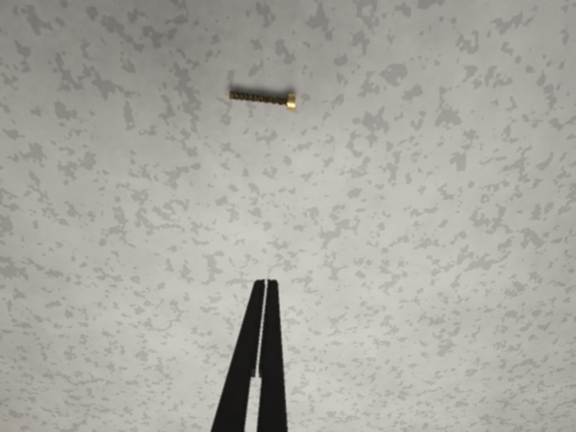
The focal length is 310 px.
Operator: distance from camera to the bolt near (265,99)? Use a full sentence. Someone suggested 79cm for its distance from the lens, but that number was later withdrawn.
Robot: The depth of the bolt near (265,99) is 18cm.
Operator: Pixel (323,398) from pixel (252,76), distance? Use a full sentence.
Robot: A straight line from pixel (323,398) to pixel (252,76) would be 33cm long.
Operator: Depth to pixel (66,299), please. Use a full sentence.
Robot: The camera depth at pixel (66,299) is 26cm.
